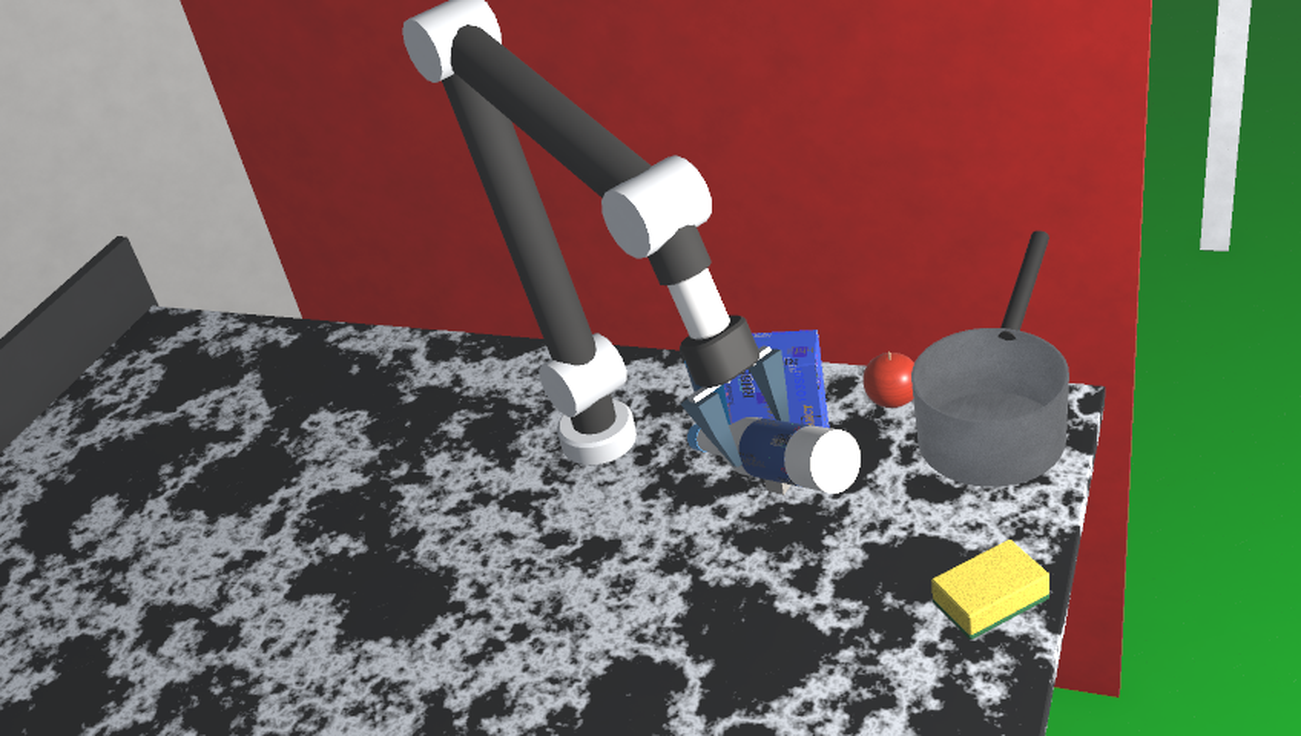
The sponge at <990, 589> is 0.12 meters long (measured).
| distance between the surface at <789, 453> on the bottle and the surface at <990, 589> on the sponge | 0.29 meters |
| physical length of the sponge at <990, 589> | 0.12 meters |
